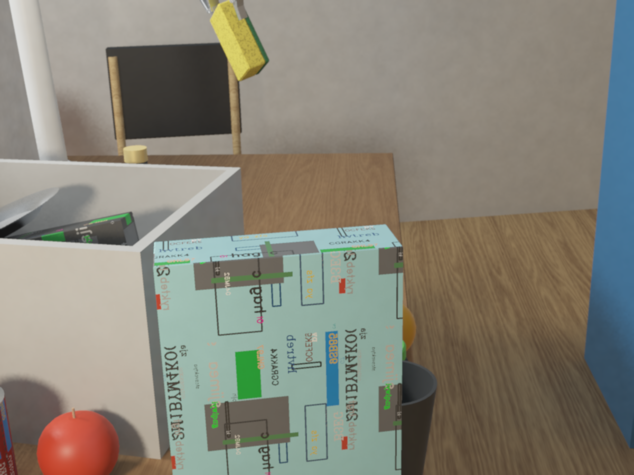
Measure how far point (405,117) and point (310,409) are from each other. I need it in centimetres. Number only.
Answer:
295.5
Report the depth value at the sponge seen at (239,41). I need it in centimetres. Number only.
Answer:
117.4
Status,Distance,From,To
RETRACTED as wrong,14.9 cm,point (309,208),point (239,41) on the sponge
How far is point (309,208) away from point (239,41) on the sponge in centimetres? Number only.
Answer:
49.7
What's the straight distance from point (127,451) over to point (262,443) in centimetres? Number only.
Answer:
25.6
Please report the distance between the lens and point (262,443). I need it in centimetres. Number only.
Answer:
65
